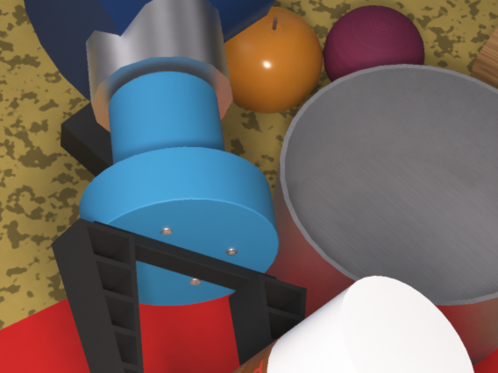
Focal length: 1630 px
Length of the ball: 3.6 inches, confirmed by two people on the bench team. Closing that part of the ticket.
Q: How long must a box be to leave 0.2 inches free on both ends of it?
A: 4 inches
